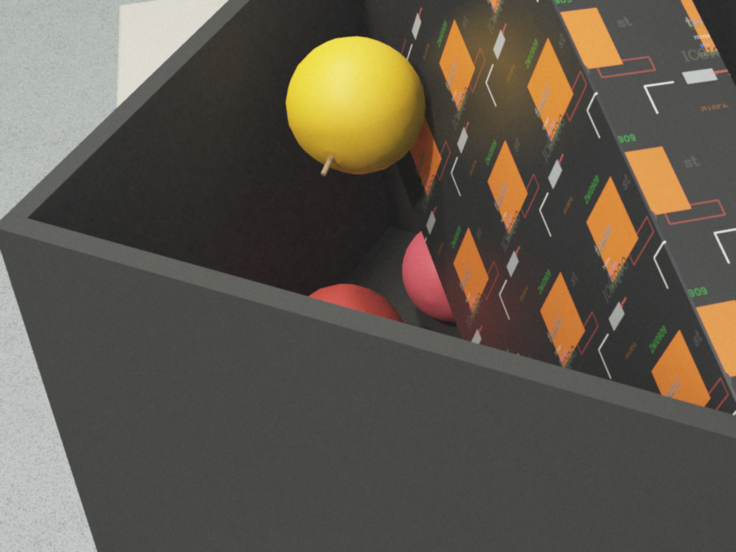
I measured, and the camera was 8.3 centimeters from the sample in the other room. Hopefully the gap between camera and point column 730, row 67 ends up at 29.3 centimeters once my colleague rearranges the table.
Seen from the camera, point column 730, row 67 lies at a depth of 82.2 centimeters.
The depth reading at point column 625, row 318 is 63.3 centimeters.
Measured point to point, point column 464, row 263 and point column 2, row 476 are 138.3 centimeters apart.
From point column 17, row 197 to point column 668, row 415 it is 202.4 centimeters.
